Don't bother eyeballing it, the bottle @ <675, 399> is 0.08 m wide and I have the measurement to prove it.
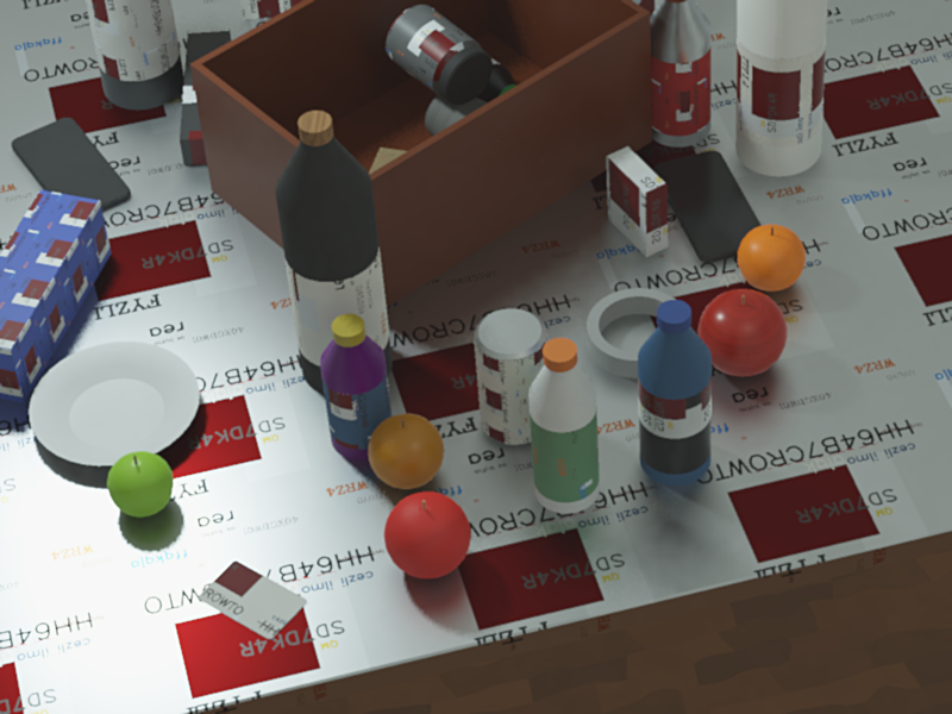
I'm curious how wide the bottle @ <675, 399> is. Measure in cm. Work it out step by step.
Real size = 8.0 cm, as given
So the width is 8.0 cm.
